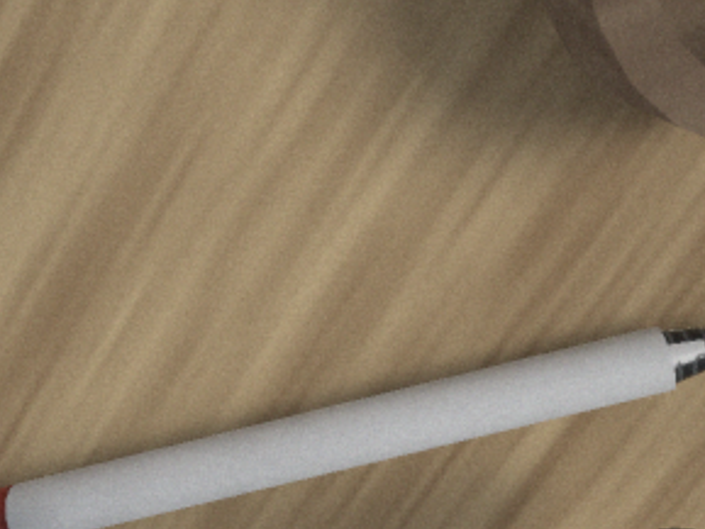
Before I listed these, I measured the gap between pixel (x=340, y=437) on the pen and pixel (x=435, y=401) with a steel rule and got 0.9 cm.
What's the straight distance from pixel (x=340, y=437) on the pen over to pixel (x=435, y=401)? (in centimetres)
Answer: 0.9 cm
